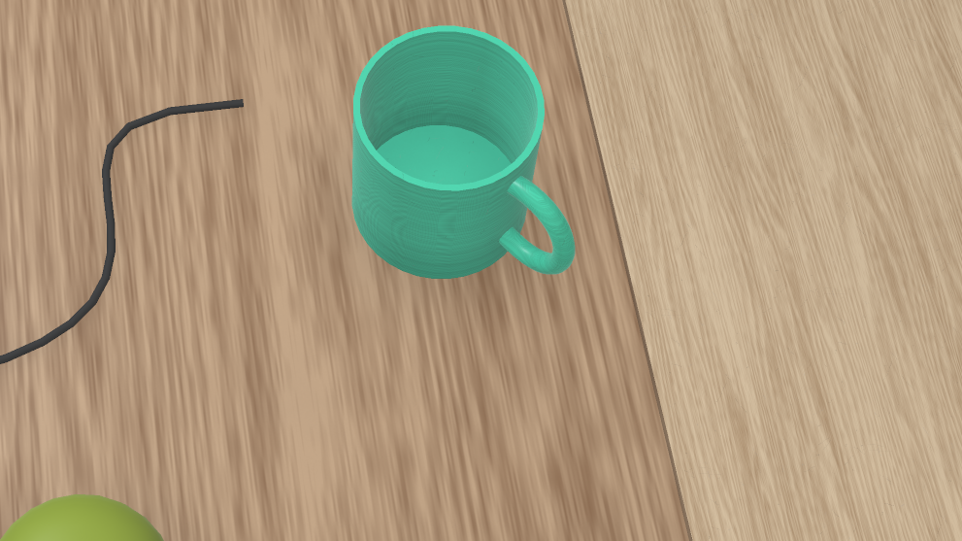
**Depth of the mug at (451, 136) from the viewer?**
0.929 metres

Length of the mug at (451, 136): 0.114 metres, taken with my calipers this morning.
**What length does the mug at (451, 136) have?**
0.114 metres

